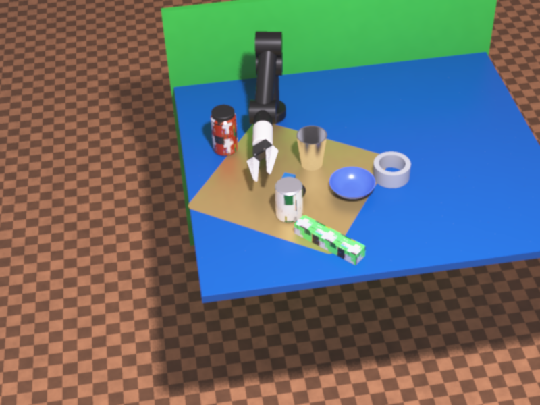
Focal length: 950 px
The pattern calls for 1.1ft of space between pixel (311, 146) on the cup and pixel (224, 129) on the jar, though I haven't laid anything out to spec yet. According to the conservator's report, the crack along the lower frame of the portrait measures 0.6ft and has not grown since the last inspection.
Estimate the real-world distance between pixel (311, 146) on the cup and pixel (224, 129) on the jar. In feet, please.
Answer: Approximately 0.9ft
